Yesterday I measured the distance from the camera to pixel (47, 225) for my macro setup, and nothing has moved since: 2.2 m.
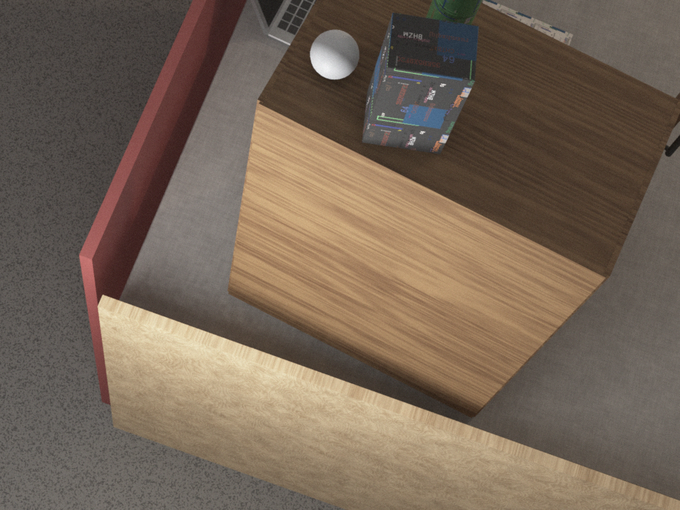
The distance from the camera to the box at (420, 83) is 1.04 m.
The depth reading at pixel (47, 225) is 2.2 m.
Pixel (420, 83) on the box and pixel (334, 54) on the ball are 0.12 m apart.
